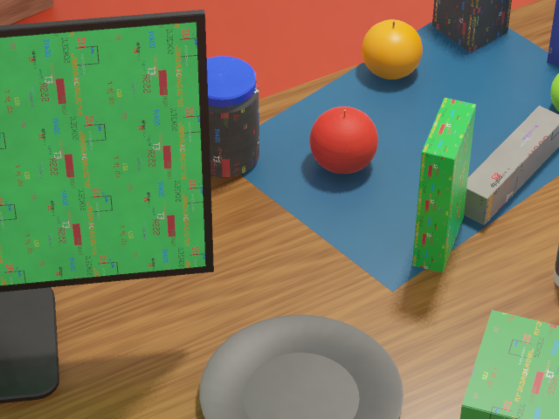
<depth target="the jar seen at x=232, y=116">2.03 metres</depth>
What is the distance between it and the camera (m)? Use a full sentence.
The jar seen at x=232, y=116 is at a depth of 2.03 metres.
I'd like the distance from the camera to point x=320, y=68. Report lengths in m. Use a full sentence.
The z-distance from the camera to point x=320, y=68 is 3.68 metres.
